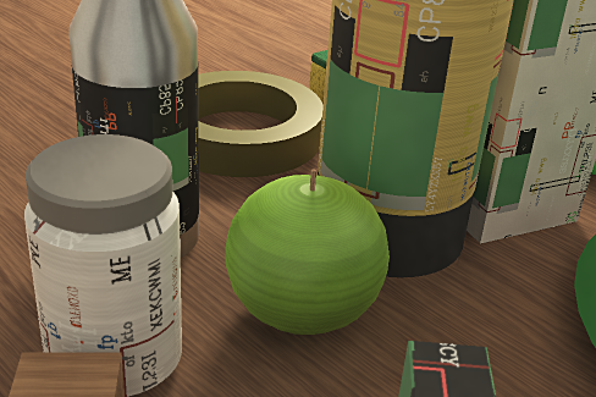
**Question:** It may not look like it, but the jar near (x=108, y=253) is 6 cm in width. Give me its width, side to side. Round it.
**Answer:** 6 cm

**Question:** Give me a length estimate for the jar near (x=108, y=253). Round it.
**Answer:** 9 cm

